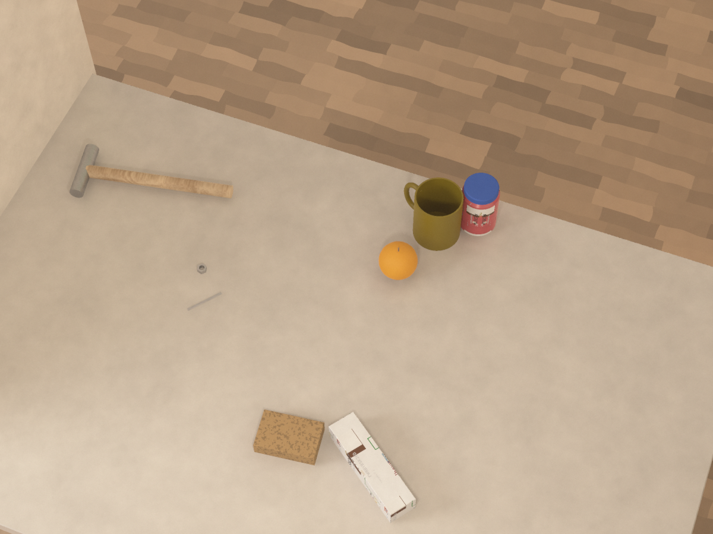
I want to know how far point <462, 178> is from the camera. 3.67 m
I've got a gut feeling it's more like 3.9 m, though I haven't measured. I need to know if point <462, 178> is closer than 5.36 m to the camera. yes
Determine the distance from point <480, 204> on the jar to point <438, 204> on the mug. 0.12 m
